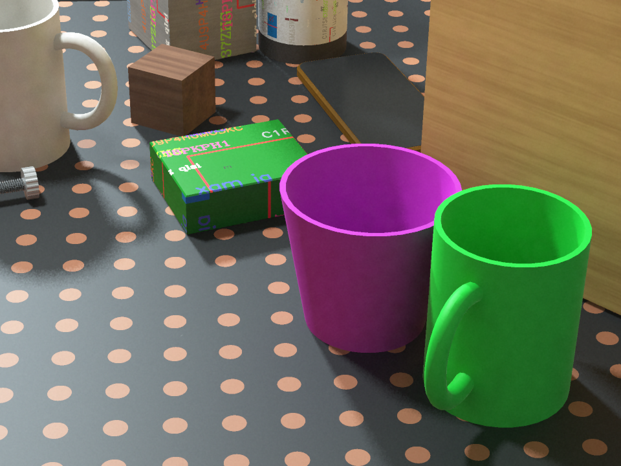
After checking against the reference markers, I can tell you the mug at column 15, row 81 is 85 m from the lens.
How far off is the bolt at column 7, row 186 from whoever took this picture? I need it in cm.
I'd estimate 84 centimeters.
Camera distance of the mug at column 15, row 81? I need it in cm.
I think there's been a mix-up: it looks like 84.7 centimeters, not 85 m.
